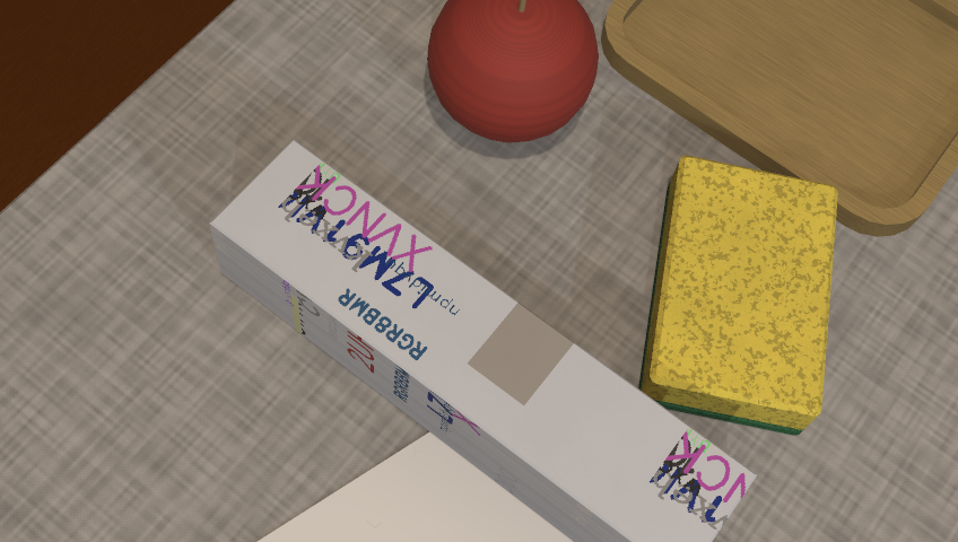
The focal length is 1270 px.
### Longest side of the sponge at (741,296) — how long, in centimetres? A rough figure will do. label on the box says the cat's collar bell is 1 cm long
10

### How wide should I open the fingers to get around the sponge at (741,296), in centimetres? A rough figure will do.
7

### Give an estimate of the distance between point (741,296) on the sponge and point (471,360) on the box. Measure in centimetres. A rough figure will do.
11

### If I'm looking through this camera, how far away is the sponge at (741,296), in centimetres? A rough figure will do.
48

